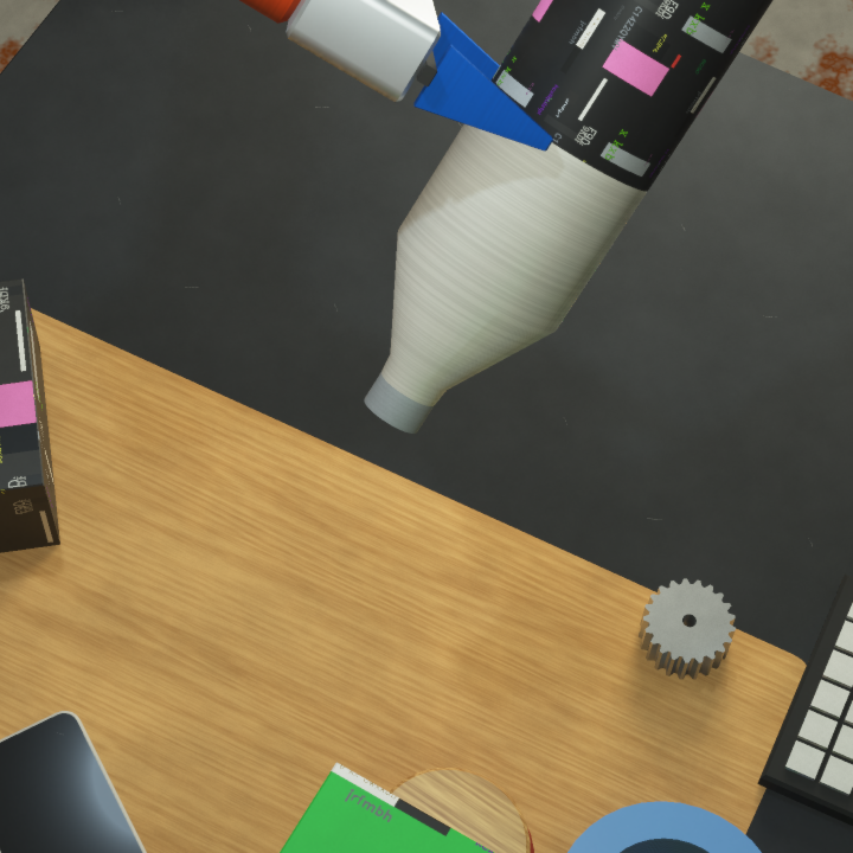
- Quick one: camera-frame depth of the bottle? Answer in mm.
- about 980 mm
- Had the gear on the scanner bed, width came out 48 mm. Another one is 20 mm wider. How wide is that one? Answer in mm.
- 68 mm
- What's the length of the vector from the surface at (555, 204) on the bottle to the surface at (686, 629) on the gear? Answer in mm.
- about 306 mm
